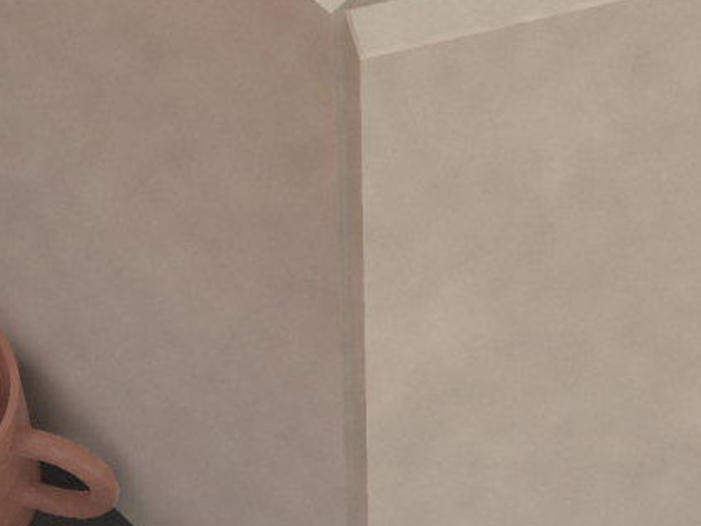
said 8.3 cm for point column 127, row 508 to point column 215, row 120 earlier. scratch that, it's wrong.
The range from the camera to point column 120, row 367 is 103 cm.
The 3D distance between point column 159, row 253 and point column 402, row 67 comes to 21.9 cm.
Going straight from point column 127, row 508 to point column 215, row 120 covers 35.2 cm.
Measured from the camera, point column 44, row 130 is 93 cm away.
